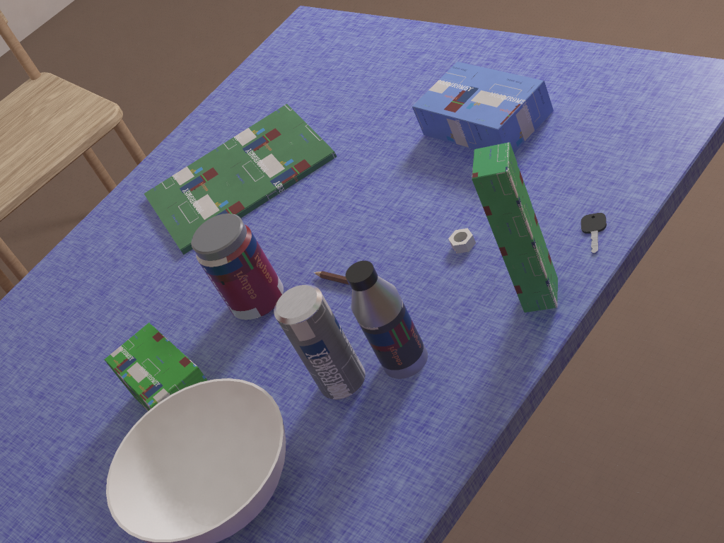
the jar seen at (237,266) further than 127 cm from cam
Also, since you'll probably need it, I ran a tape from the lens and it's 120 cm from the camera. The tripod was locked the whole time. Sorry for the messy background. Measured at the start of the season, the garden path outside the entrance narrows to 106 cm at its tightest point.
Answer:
no
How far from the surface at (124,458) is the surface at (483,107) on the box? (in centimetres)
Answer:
56
